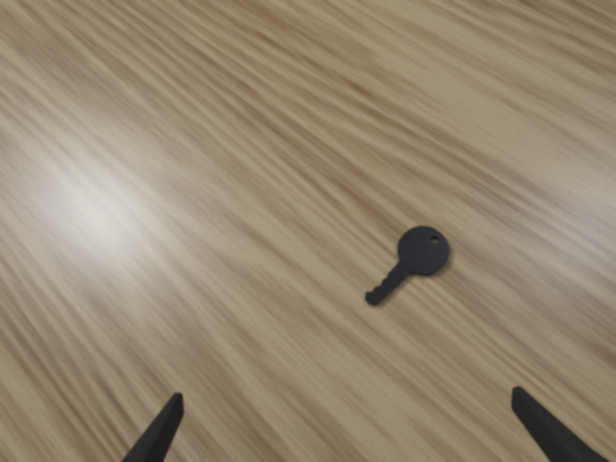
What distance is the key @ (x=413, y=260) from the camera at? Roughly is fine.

Its depth is about 24 centimetres.

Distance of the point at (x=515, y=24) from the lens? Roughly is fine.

That's 28 centimetres.

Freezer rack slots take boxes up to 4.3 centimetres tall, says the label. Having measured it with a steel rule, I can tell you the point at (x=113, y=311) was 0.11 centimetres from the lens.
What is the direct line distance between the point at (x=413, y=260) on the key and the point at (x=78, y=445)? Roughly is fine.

Just about 18 centimetres.

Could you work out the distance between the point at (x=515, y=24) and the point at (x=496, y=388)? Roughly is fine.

They're about 21 centimetres apart.

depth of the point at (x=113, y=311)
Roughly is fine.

I think there's been a mix-up: it looks like 25 centimetres, not 0.11 centimetres.

